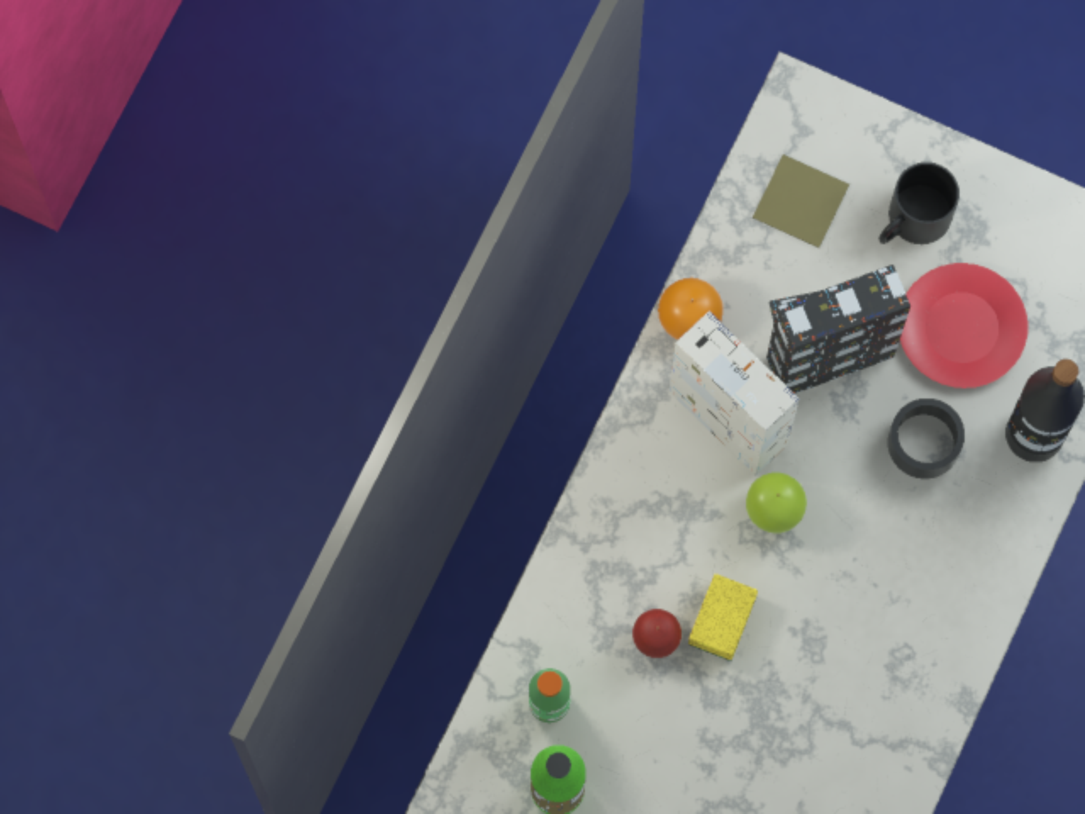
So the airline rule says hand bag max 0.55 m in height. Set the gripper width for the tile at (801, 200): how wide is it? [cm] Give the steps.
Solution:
Depth ≈ 492.7 cm
Edges: (769, 185), (833, 216)
Apparent size = √((833 − 769)² + (216 − 185)²) = 71 px
Focal length ≈ 3780 px
Real size = depth × apparent size ÷ focal length = 492.7 × 71 ÷ 3780 = 9.3 cm
